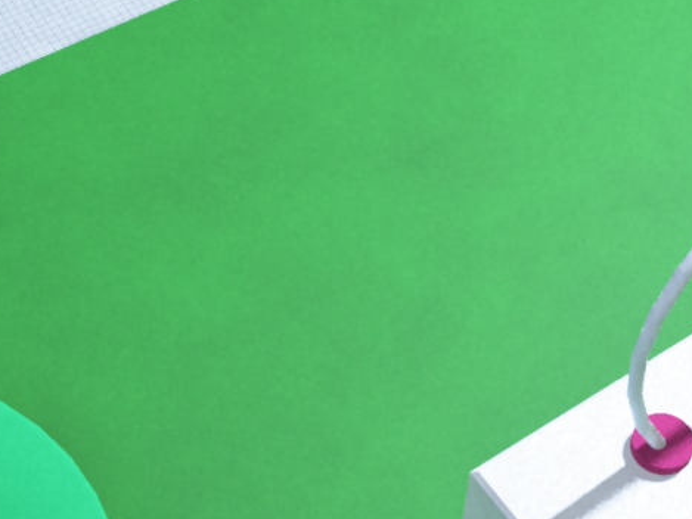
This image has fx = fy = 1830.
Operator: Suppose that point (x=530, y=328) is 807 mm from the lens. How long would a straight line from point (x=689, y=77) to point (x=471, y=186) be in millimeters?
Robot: 128 mm
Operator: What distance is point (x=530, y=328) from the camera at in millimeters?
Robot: 807 mm
